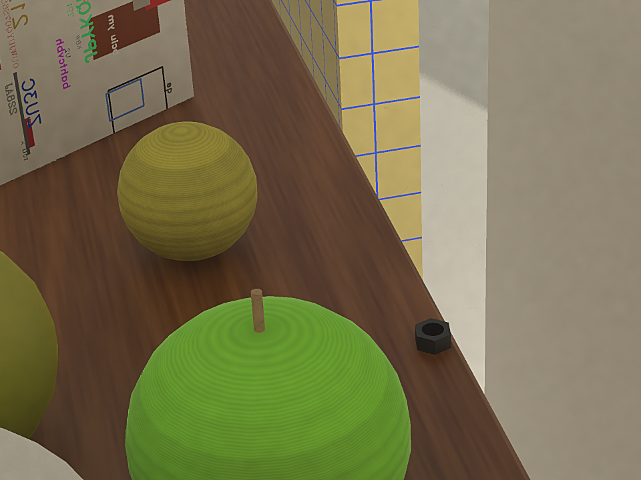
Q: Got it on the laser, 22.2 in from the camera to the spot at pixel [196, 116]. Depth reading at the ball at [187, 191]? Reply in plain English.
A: 17.9 in.
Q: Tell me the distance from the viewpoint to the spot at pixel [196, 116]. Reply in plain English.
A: The stated value is 22.2 in.
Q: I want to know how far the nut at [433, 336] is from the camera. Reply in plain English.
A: Depth: 17.1 in.
